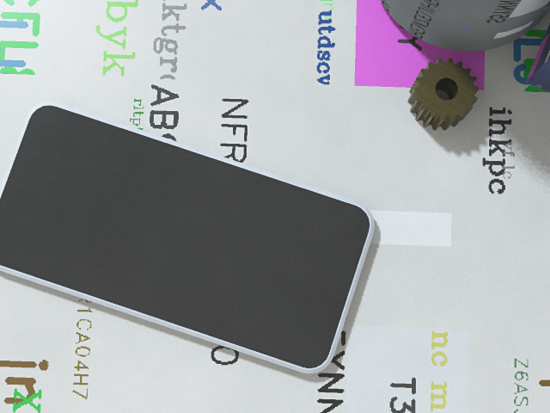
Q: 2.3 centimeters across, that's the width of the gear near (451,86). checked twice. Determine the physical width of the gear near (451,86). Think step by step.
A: True size = 2.3 cm (your figure)
Answer: 2.3 cm
